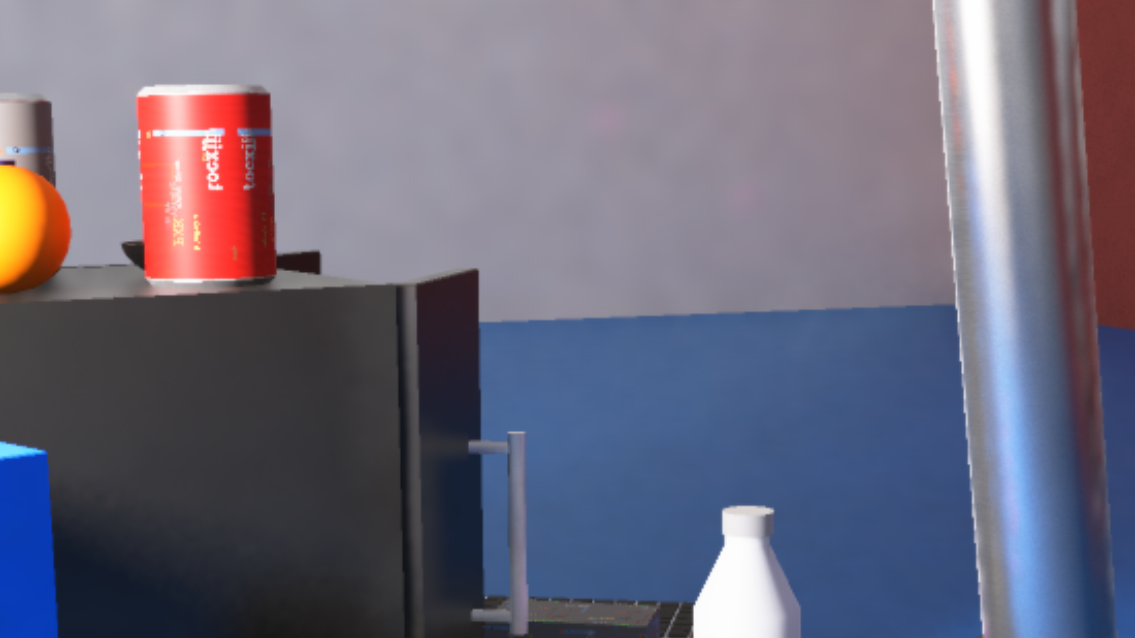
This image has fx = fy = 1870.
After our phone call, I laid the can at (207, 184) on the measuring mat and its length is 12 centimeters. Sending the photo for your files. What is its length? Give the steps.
Actual size = 12.0 cm (your figure)
Answer: 12.0 cm
